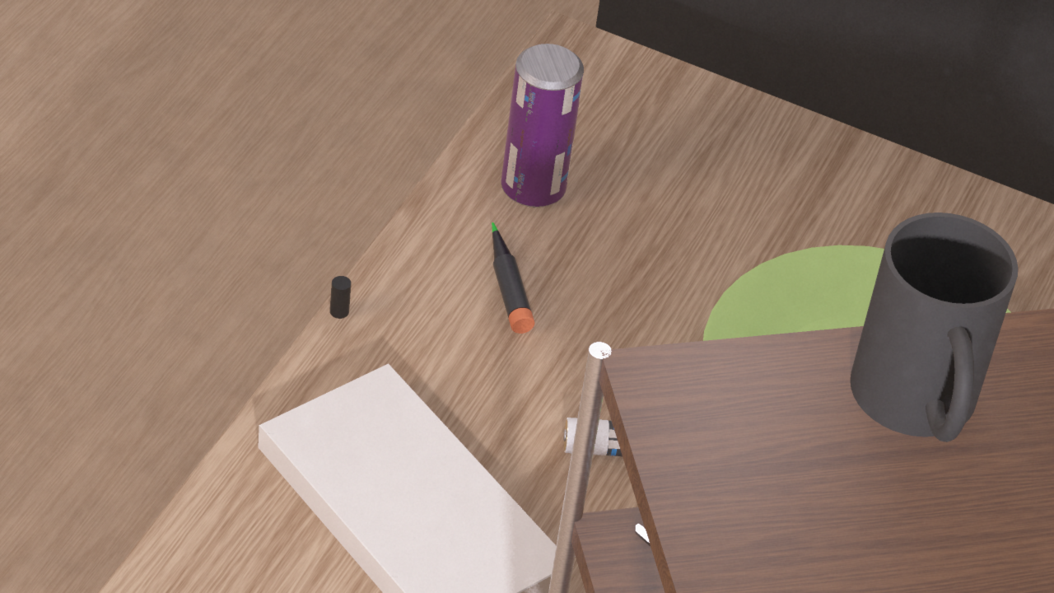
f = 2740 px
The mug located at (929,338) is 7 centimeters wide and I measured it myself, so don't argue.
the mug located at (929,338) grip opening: 7 centimeters
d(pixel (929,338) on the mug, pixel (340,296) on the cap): 76 centimeters
